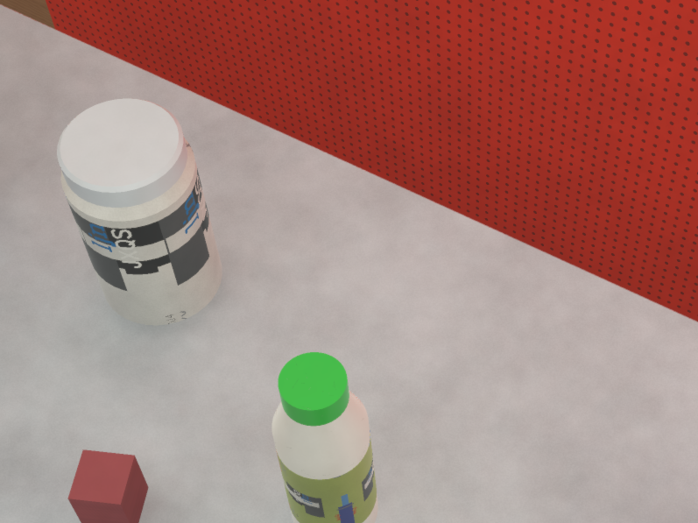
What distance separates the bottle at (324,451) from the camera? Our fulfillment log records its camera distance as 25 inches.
25 inches

